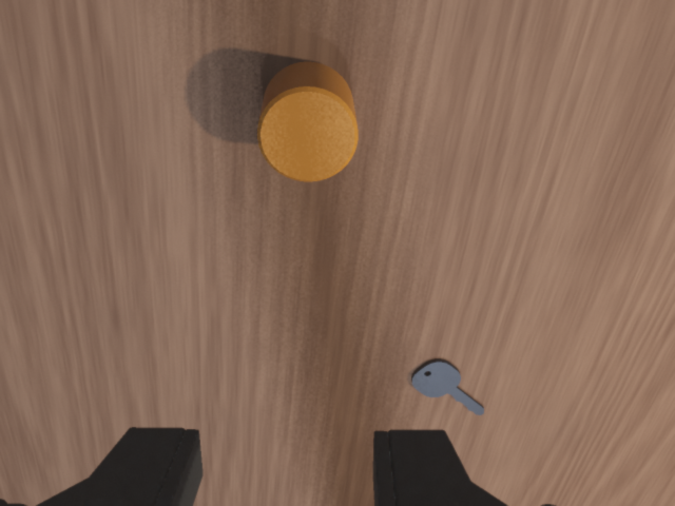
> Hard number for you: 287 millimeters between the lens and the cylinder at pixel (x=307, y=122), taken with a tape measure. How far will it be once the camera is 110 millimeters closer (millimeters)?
It works out to 177 millimeters.
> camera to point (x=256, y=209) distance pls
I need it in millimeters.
It's 362 millimeters away.
